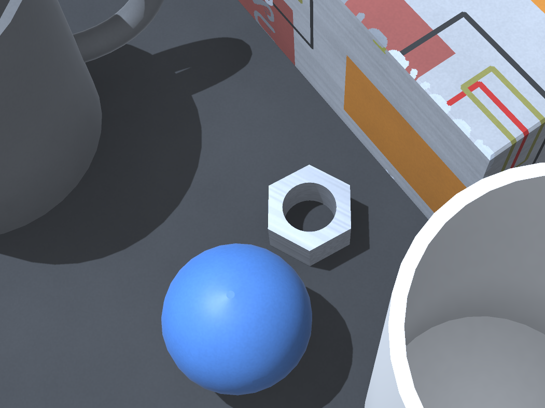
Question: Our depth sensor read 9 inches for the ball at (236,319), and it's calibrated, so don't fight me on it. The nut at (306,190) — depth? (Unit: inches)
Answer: 11 inches

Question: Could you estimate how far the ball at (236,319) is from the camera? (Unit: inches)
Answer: 9 inches

